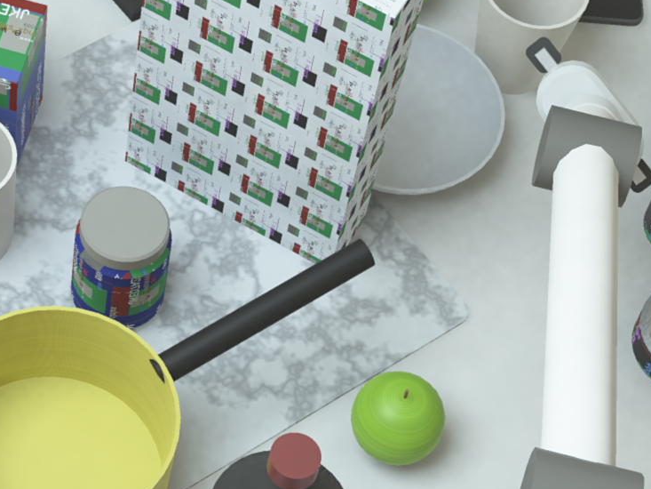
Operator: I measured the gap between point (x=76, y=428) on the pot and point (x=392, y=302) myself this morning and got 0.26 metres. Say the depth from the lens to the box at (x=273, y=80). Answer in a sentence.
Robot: The box at (x=273, y=80) is at a depth of 1.65 metres.
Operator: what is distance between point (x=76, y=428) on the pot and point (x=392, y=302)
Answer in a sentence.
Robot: From point (x=76, y=428) on the pot to point (x=392, y=302) it is 0.26 metres.
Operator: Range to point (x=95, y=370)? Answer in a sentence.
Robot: The distance between the lens and point (x=95, y=370) is 1.69 metres.
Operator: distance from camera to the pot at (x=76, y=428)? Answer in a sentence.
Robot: The depth of the pot at (x=76, y=428) is 1.69 metres.
